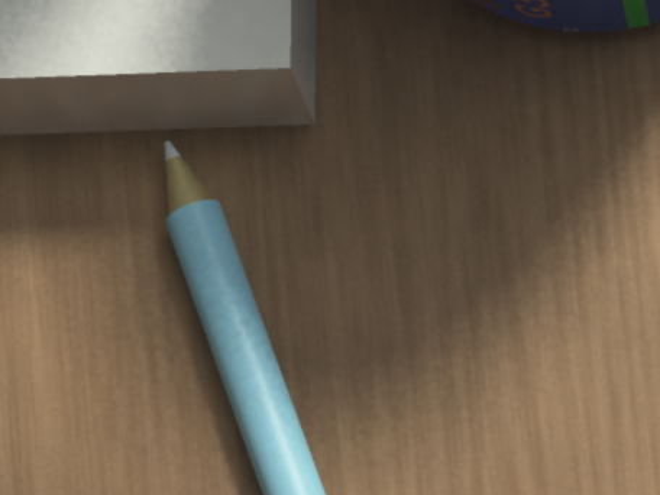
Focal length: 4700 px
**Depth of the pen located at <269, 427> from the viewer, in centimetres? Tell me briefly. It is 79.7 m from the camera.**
79.7 m can't be right. It looks like about 79.7 cm.

